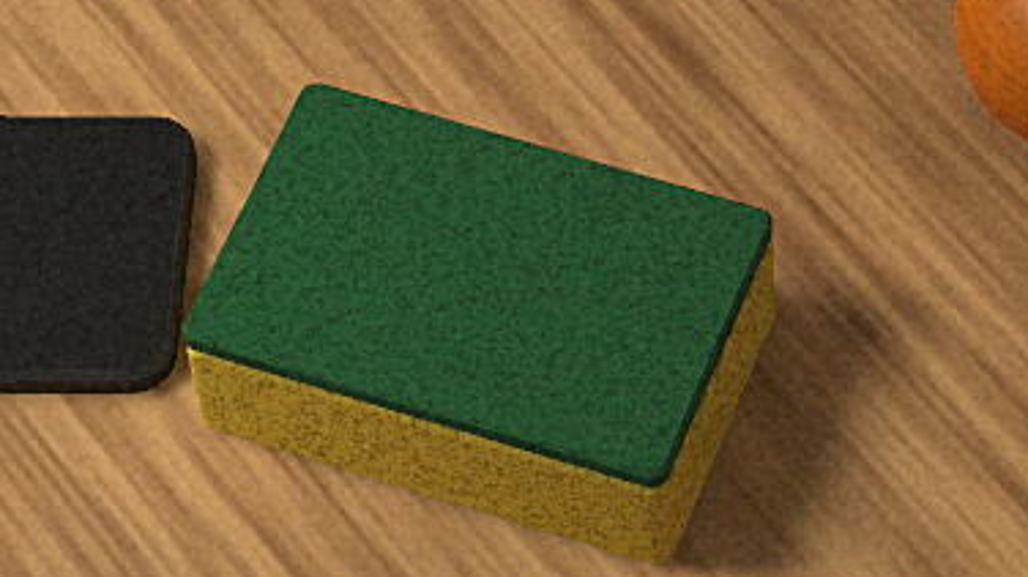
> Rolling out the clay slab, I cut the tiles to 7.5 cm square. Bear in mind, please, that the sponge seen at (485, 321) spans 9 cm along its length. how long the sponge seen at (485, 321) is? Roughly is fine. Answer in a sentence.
The overall length of the sponge seen at (485, 321) works out to 9 cm.
